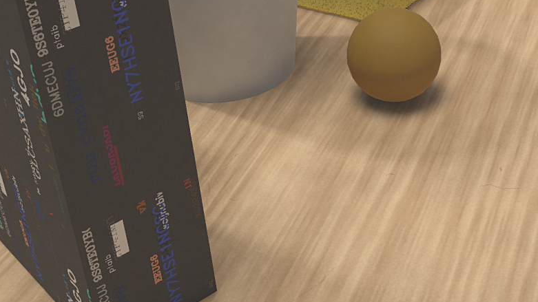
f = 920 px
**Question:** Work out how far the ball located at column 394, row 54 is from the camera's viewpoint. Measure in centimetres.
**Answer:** 36.8 centimetres

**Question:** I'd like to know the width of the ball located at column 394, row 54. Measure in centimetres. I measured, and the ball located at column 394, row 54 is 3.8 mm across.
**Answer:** About 3.8 centimetres, going by the photo. Is 3.8 mm a typo?

